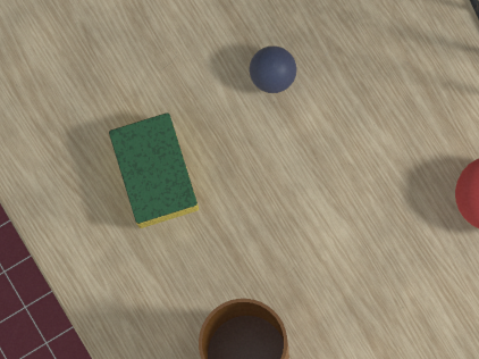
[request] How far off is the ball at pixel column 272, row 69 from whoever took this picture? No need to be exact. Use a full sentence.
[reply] The camera sees the ball at pixel column 272, row 69 at a depth of 204 cm.
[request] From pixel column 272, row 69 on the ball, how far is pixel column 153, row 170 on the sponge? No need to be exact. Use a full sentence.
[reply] A string stretched from pixel column 272, row 69 on the ball to pixel column 153, row 170 on the sponge would measure 14 cm.
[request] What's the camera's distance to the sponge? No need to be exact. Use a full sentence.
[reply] The camera sees the sponge at a depth of 202 cm.
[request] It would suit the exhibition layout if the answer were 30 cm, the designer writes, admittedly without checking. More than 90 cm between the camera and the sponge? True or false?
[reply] True
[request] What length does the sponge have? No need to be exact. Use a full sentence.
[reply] The true length of the sponge, not its pixel size, is 9 cm.
